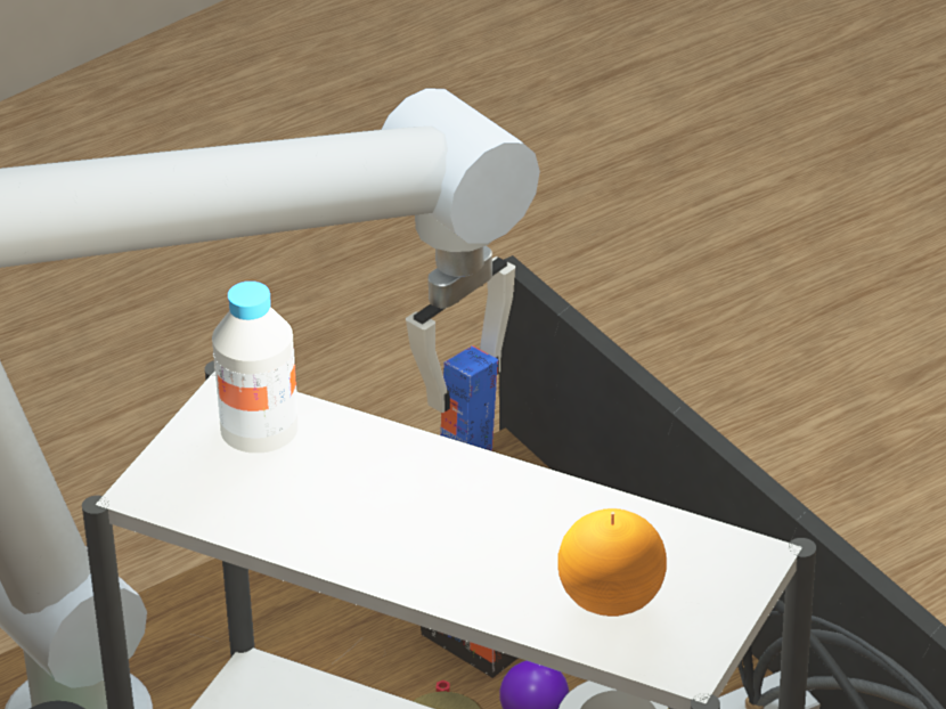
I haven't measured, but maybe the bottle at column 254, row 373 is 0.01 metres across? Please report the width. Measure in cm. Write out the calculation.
Depth ≈ 233.8 cm
Edge pixels: (214, 370), (293, 364)
Size in the image = √((293 − 214)² + (370 − 364)²) = 79 px
Focal length ≈ 3160 px
Real size = depth × size in the image / focal length = 233.8 × 79 / 3160 = 5.8 cm
